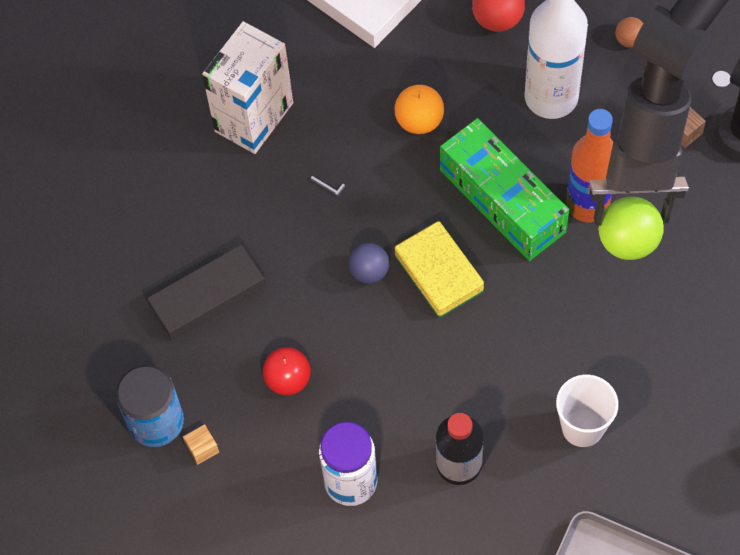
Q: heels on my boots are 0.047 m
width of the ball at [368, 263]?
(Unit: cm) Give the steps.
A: Distance: about 255.4 cm
Opposite edges: (348, 263), (388, 263)
Apparent span = 388 - 348 = 40 px
Focal length: about 1920 px
Real span = distance * apparent span / focal length = 255.4 * 40 / 1920 = 5.3 cm
